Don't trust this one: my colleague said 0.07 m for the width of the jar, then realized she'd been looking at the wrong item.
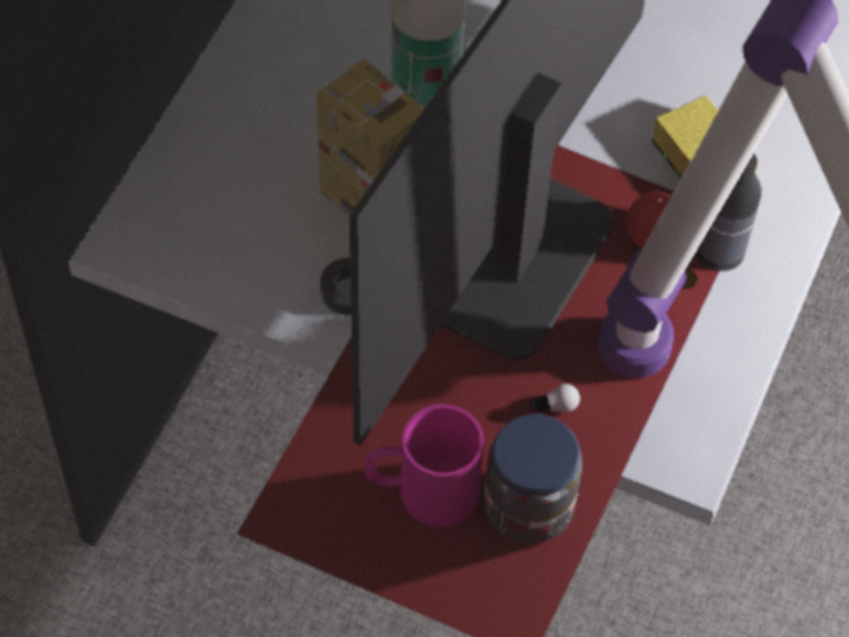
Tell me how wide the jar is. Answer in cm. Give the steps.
Depth ≈ 196.5 cm
Edges: (487, 470), (577, 487)
Span in the image = √((577 − 487)² + (487 − 470)²) = 92 px
Focal length ≈ 2090 px
Actual span = depth × span in the image ÷ focal length = 196.5 × 92 ÷ 2090 = 8.6 cm
